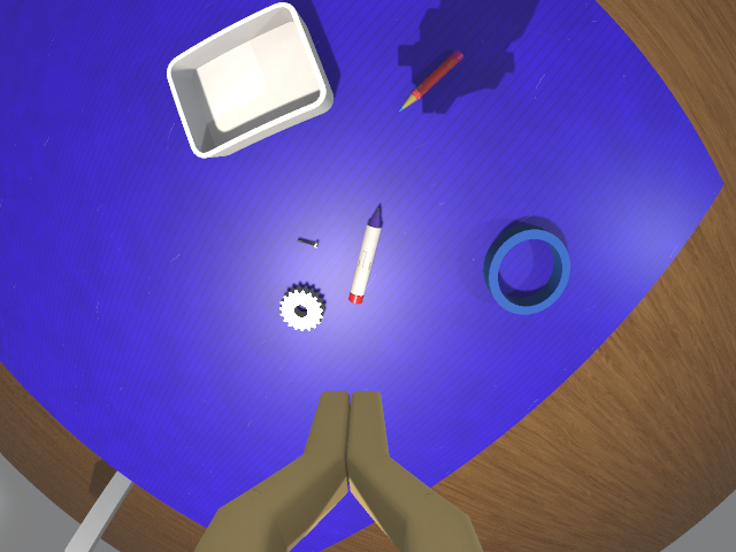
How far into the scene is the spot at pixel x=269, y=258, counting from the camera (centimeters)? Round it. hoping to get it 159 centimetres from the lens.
39
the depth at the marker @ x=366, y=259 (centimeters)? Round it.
37
